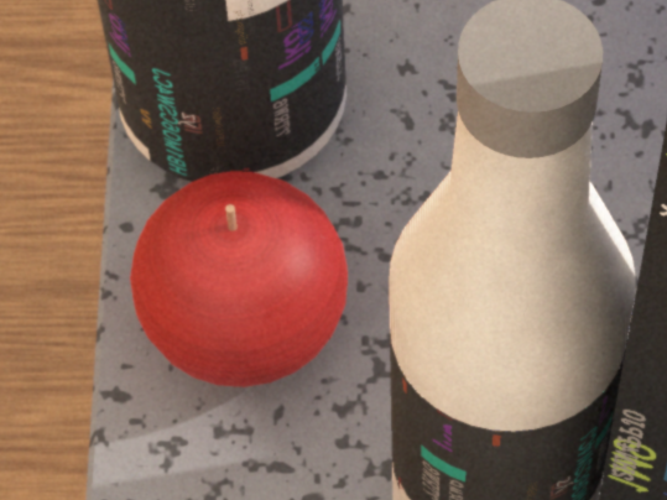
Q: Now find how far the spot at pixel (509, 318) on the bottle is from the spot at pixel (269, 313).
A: roughly 141 mm
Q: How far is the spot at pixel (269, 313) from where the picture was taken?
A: roughly 637 mm
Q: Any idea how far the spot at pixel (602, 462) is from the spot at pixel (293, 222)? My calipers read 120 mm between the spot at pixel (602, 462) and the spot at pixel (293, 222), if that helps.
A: 120 mm
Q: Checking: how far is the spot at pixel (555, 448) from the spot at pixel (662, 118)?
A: roughly 207 mm
